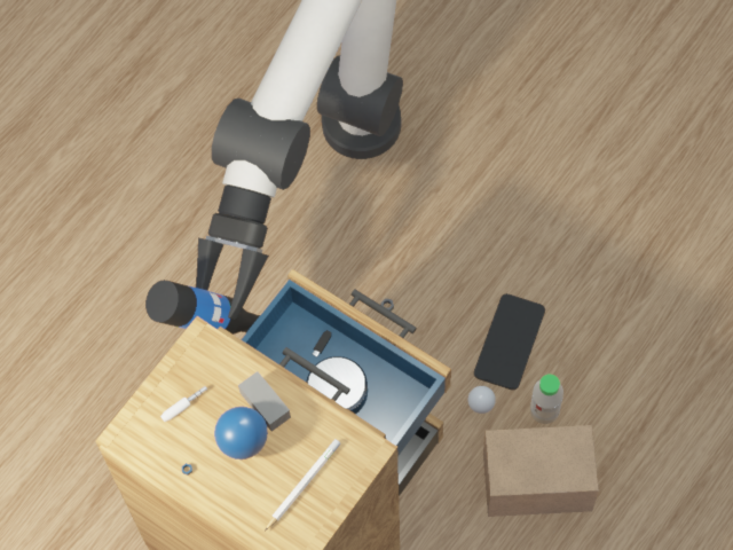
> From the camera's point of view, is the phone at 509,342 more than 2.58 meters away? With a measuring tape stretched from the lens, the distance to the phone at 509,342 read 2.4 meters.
no
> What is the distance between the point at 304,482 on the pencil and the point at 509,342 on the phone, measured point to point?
0.59 meters
